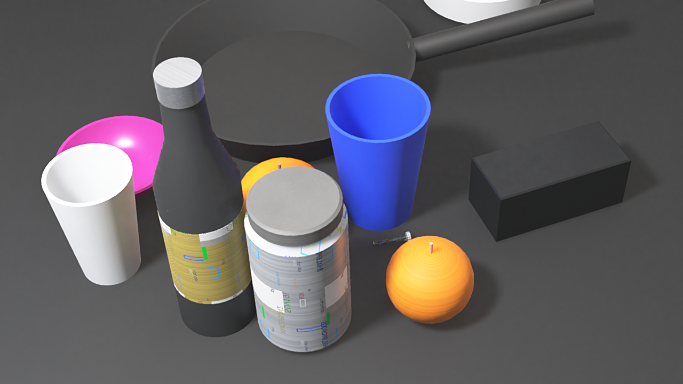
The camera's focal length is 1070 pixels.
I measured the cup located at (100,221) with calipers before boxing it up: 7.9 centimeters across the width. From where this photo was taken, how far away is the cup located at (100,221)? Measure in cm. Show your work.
Physical size = 7.9 cm (given)
Edges: (63, 231), (134, 196)
Size in the image = √((134 − 63)² + (231 − 196)²) = 79 px
Depth = focal length × physical size / size in the image = 1070 × 7.9 / 79 = 107.0 cm
